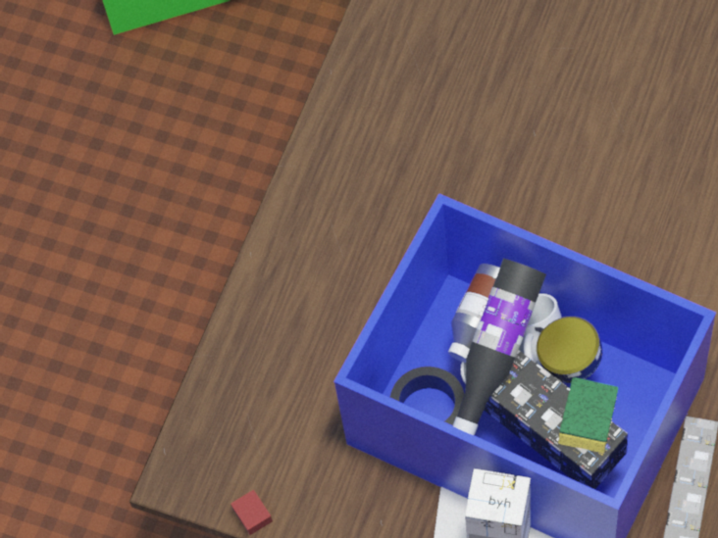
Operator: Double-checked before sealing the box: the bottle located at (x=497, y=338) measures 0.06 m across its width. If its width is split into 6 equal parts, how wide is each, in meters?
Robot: 0.01 m
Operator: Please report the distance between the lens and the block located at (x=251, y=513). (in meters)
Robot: 3.11 m
